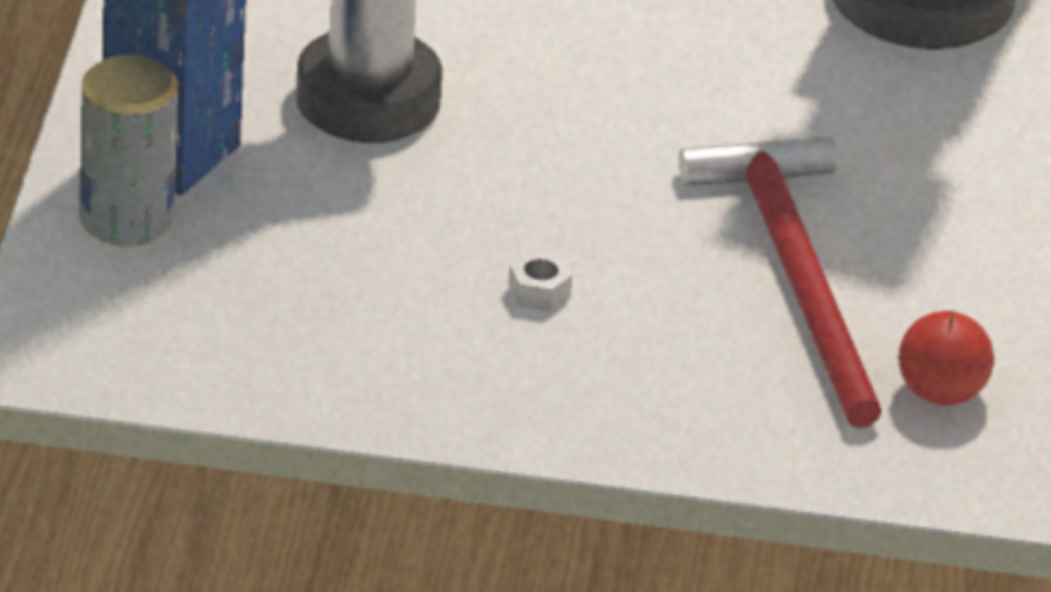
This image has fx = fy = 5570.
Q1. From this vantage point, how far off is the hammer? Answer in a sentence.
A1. In camera coordinates, the hammer has a depth of 3.87 m.

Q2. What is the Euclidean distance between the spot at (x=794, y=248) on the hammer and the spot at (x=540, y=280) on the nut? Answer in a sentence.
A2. As the crow flies, the spot at (x=794, y=248) on the hammer to the spot at (x=540, y=280) on the nut is 0.18 m.

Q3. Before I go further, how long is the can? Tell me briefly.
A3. The longest visible dimension of the can is 0.13 m.

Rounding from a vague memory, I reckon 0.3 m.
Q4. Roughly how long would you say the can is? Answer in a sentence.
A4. The true length of the can, not its pixel size, is 0.13 m.

